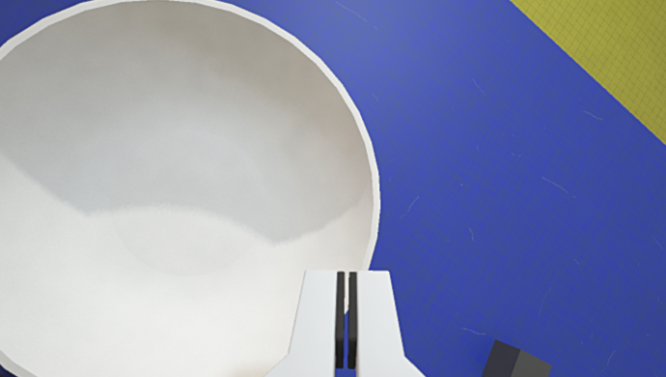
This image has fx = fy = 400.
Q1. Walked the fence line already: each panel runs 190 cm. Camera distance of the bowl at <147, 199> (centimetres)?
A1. 18.5

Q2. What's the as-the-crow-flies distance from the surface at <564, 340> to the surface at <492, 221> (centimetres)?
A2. 8.4

